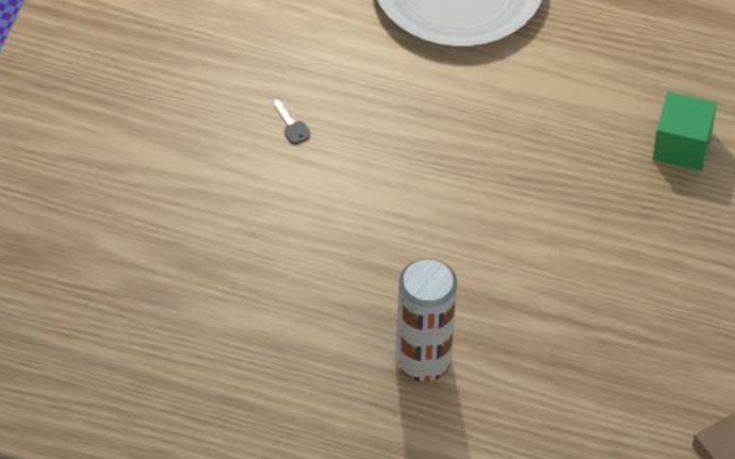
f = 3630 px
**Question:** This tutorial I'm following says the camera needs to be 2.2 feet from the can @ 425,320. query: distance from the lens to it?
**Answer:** 10.8 feet

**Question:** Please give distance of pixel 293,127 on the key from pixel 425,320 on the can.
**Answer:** 1.1 feet

